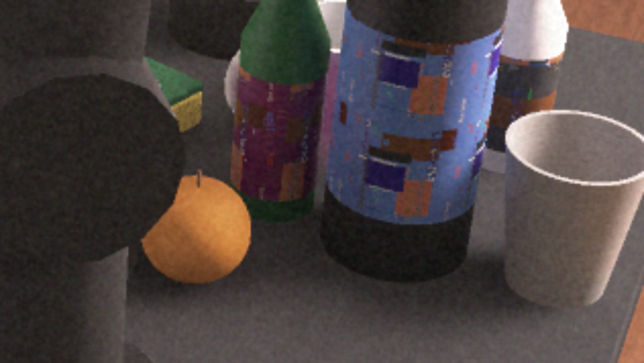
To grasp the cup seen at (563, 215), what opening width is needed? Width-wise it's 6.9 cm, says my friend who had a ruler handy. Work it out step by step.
Physical size = 6.9 cm (given)
There's nothing to calculate: the width is 6.9 cm.
